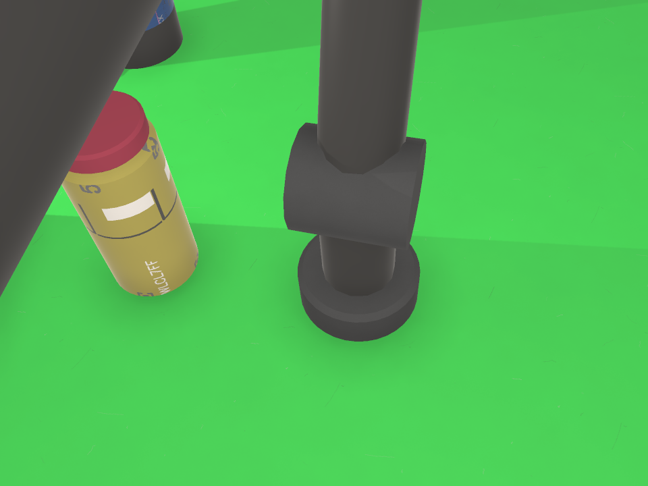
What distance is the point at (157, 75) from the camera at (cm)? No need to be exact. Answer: Somewhere near 64 cm.
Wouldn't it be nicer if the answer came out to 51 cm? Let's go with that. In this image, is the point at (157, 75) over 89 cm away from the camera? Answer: No
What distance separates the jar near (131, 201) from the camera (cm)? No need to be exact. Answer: It's roughly 40 cm from the lens.
